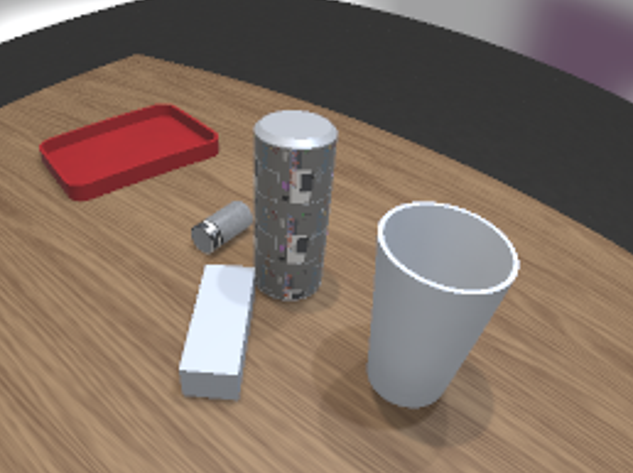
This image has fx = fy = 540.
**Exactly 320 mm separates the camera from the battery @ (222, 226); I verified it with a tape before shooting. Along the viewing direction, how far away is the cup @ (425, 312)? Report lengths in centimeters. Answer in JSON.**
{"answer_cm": 20}

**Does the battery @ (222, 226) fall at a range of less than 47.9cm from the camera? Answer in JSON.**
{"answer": true}

